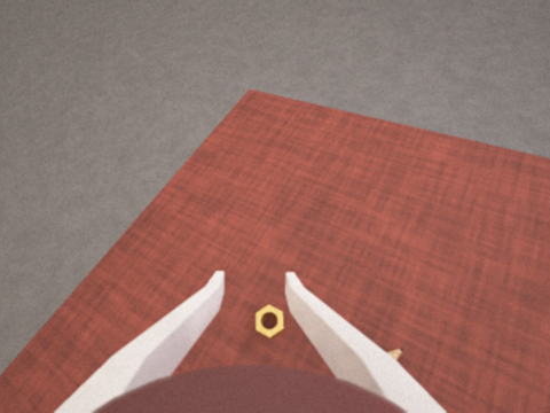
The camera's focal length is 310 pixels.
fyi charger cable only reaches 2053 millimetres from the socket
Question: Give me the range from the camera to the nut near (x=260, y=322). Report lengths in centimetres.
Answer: 21.8cm

